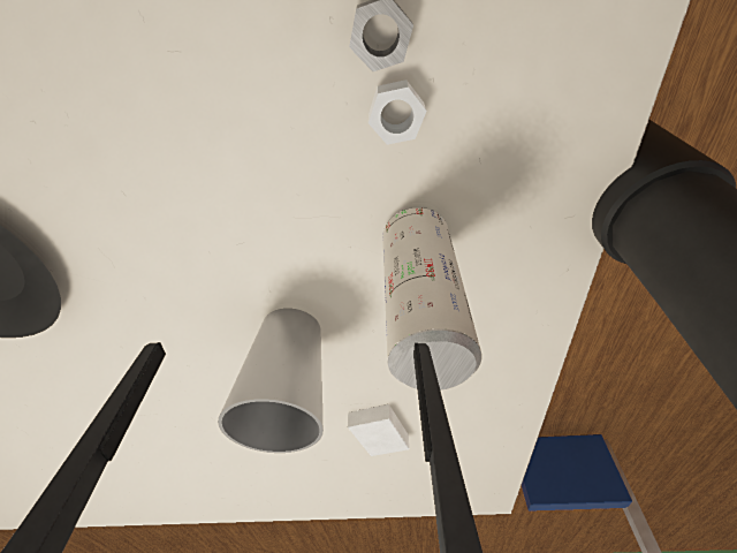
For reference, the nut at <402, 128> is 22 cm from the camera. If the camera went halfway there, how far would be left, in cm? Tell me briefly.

That comes to 11 cm.

